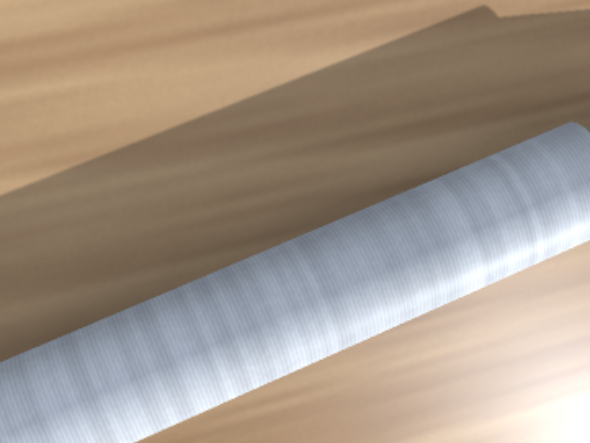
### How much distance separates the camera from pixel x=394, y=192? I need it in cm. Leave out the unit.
16.3

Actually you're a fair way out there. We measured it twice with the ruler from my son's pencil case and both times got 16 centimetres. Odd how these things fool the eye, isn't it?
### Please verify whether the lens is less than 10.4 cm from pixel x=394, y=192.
Nope

